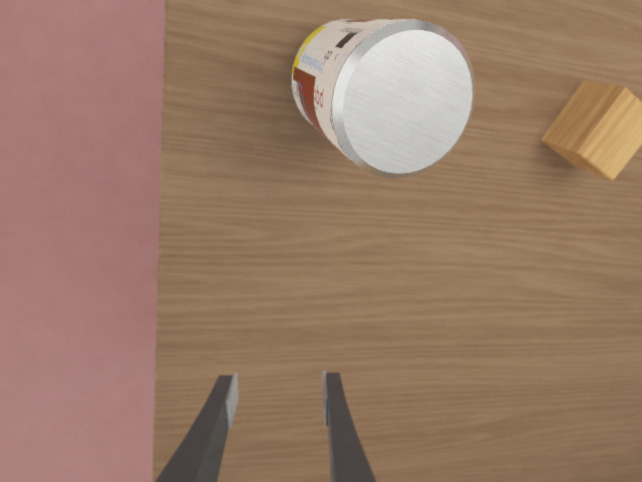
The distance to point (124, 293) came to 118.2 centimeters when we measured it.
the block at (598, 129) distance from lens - 32.9 centimeters
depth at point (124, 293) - 118.2 centimeters
